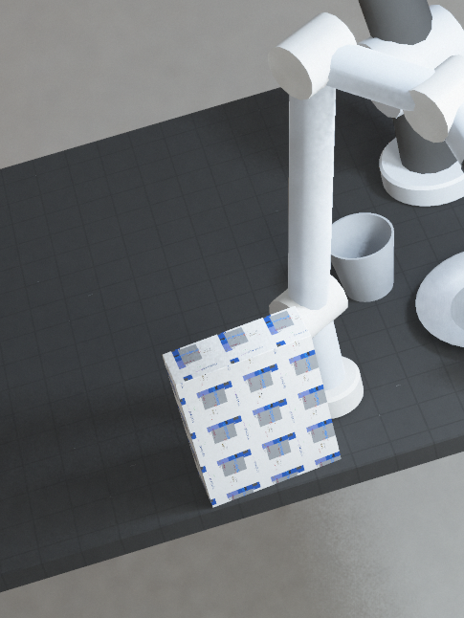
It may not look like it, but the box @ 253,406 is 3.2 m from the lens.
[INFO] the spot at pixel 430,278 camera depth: 3.56 m
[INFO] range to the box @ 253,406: 3.2 m
